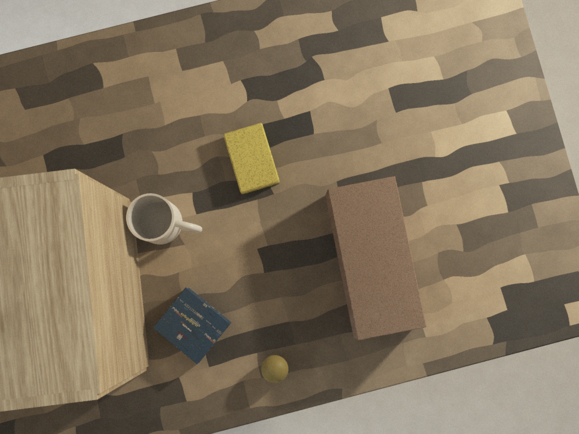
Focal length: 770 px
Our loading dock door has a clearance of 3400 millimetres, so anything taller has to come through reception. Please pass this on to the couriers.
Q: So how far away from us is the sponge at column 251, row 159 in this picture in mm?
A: 1144
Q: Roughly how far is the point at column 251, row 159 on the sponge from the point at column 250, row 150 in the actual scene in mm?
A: 14
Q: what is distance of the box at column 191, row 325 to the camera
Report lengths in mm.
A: 1114
